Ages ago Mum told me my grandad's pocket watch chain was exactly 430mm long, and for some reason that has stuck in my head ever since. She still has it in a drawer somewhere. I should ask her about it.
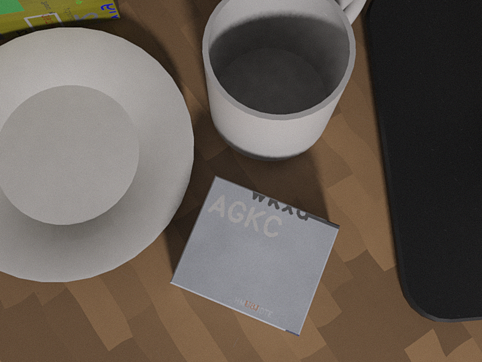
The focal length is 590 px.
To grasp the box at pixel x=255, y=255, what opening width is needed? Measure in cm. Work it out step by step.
Distance from the camera ≈ 33.5 cm
Edges: (192, 228), (318, 280)
Apparent size = √((318 - 192)² + (280 - 228)²) = 136 px
Physical size = distance from the camera × apparent size / focal length = 33.5 × 136 / 590 = 7.7 cm
